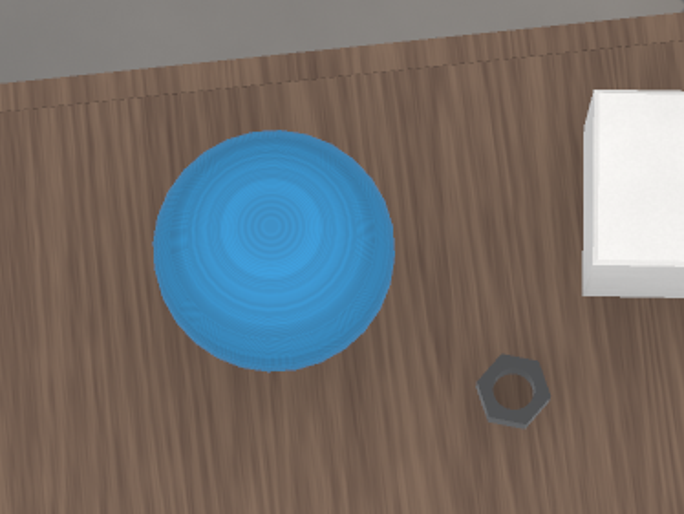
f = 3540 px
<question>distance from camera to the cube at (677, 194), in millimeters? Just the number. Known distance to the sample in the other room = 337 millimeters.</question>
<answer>839</answer>
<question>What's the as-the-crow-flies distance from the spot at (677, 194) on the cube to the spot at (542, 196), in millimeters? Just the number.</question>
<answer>53</answer>
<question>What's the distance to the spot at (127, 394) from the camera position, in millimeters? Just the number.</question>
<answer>875</answer>
